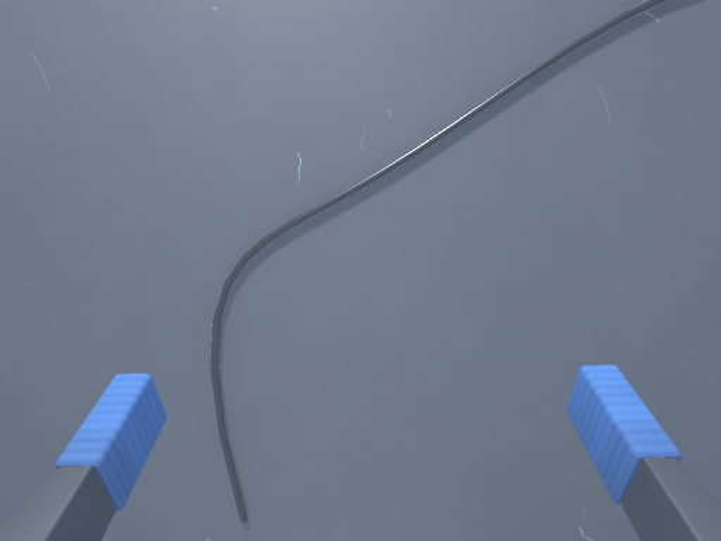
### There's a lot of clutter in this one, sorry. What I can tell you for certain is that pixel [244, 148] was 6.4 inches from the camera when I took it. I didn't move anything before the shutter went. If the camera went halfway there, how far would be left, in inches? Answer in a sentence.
That would be 3.2 inches.

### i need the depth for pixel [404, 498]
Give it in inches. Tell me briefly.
Depth: 7.1 inches.

